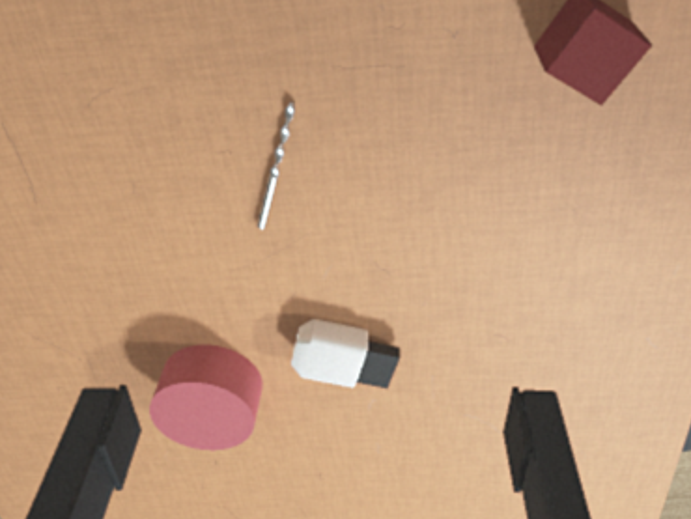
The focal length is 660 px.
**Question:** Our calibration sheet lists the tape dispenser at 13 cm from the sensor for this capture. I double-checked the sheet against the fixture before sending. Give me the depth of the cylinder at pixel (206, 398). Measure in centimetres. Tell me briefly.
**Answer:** Along the camera's viewing axis, the cylinder at pixel (206, 398) is 30.8 cm out.

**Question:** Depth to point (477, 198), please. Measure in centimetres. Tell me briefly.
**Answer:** Along the camera's viewing axis, point (477, 198) is 26.2 cm out.

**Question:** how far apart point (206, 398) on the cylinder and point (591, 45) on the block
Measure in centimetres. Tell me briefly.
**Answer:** Going straight from point (206, 398) on the cylinder to point (591, 45) on the block covers 21.9 cm.

